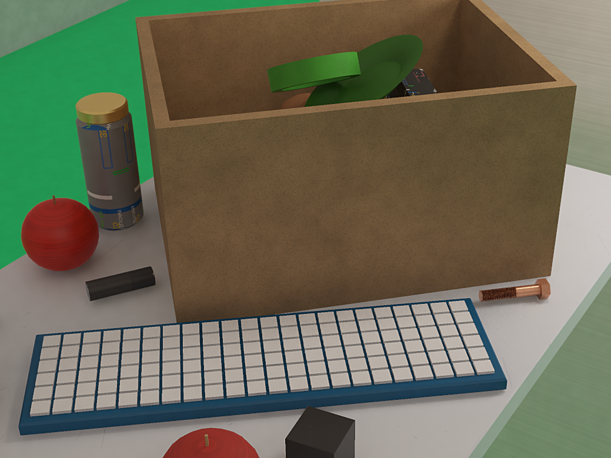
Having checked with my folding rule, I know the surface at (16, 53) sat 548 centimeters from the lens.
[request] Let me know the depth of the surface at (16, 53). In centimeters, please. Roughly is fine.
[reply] 548 centimeters
